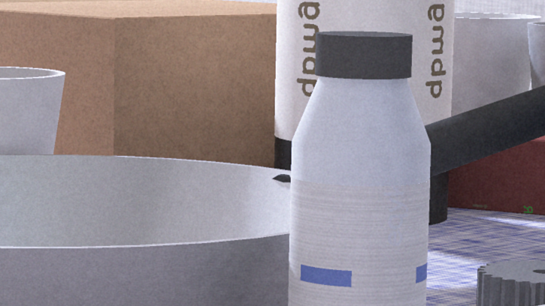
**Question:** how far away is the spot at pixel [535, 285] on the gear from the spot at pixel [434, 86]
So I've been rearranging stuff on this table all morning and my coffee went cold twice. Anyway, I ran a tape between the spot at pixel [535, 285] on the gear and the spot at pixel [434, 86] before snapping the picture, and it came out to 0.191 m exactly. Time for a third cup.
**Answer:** 0.191 m

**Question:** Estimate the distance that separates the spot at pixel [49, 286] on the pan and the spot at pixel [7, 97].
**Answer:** ~0.192 m

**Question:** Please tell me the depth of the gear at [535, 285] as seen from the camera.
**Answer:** ~0.558 m

